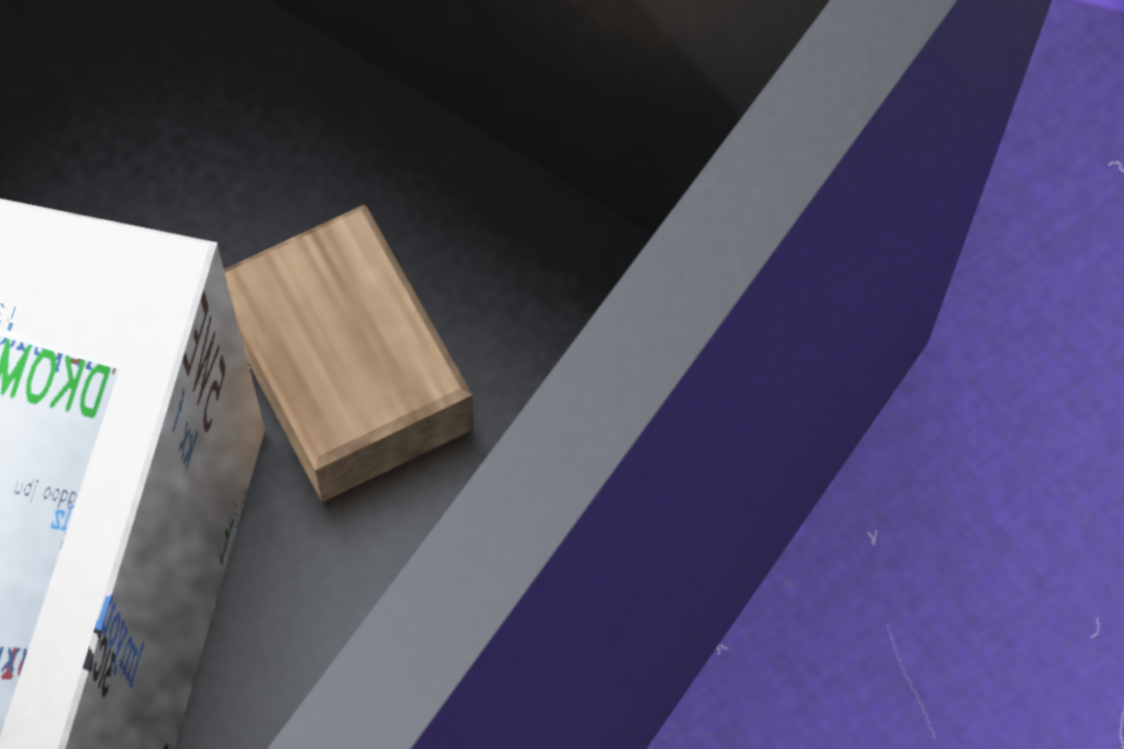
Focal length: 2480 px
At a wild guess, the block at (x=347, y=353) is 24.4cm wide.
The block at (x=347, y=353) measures 3.1cm across.
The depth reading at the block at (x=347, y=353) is 42.4cm.
